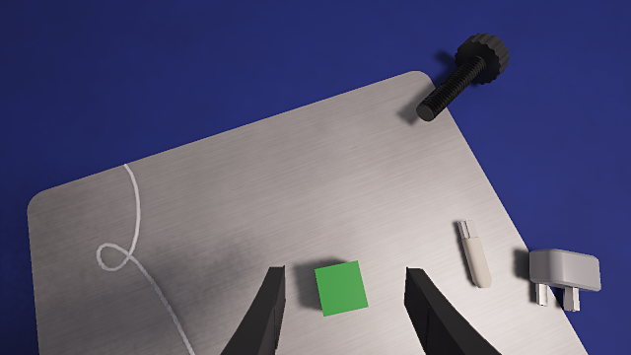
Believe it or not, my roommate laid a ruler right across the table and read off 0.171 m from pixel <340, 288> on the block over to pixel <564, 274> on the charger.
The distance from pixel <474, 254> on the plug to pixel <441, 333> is 0.197 m.
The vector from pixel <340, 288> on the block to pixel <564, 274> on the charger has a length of 0.171 m.
